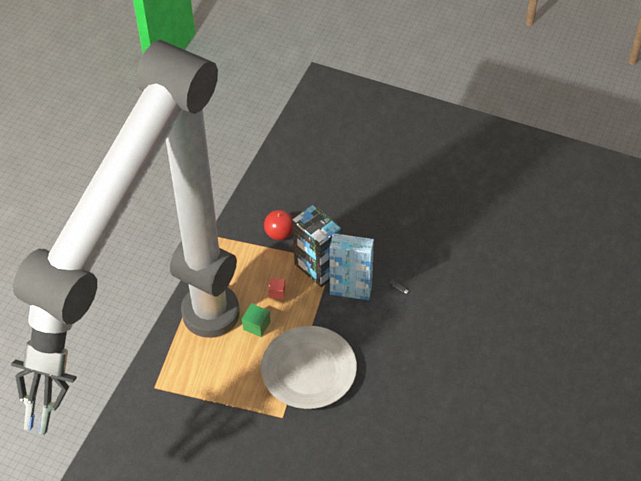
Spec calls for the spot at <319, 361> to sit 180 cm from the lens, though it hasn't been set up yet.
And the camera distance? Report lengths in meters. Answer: Roughly 2.53 m.
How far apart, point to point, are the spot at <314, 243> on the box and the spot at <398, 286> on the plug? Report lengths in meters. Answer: My estimate is 0.23 m.
